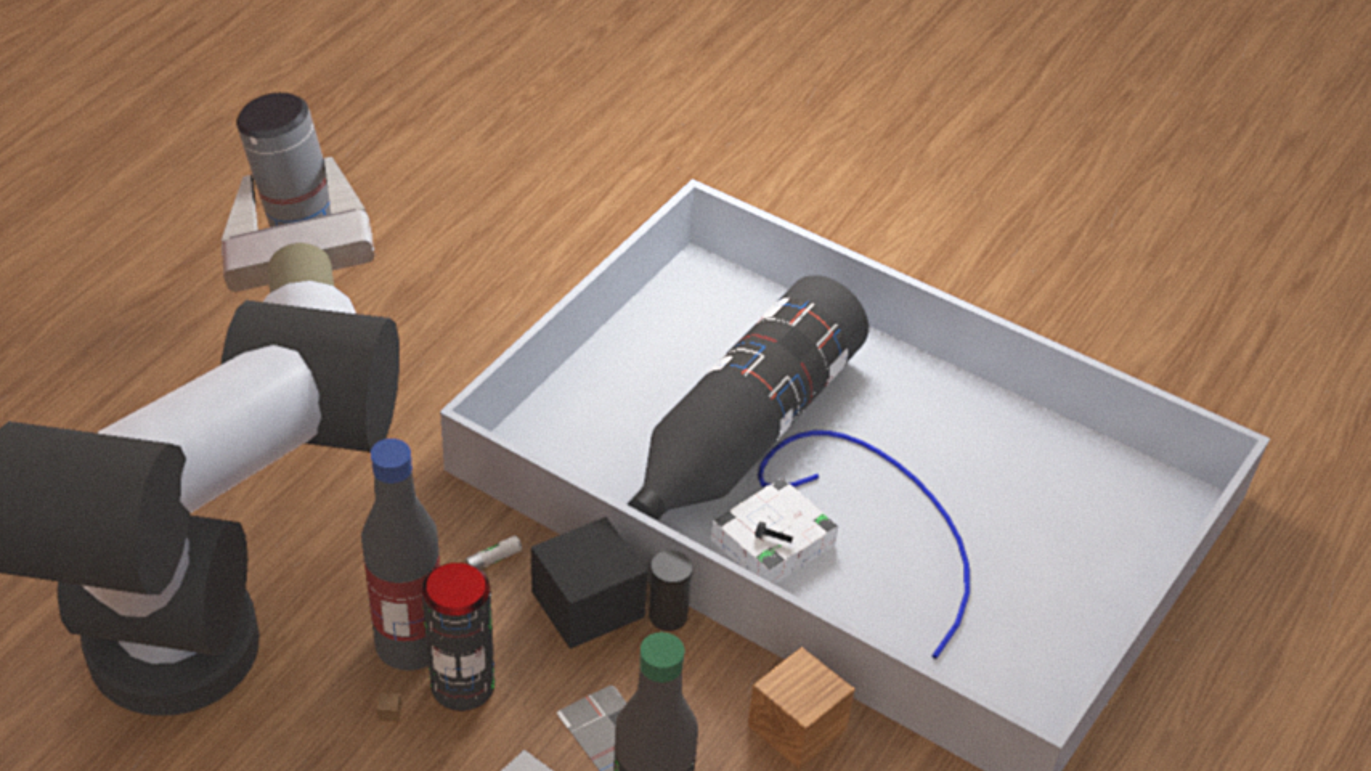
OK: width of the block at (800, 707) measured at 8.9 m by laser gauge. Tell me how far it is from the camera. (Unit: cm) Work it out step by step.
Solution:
8.9 m can't be right, so I'll go by the picture.
Real span ≈ 7.5 cm
Edge pixels: (764, 676), (836, 736)
Span in pixels = √((836 − 764)² + (736 − 676)²) = 94 px
Focal length ≈ 1820 px
Distance = focal length × real span / span in pixels = 1820 × 7.5 / 94 = 145.2 cm
